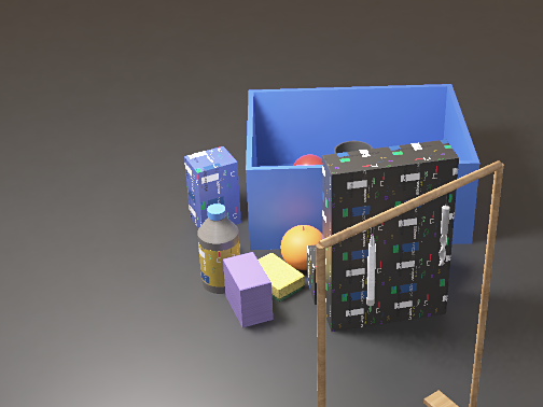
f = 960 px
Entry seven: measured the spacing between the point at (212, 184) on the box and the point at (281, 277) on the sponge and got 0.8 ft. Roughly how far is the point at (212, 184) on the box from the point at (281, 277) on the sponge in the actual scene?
0.8 ft
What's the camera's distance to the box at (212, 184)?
about 6 ft
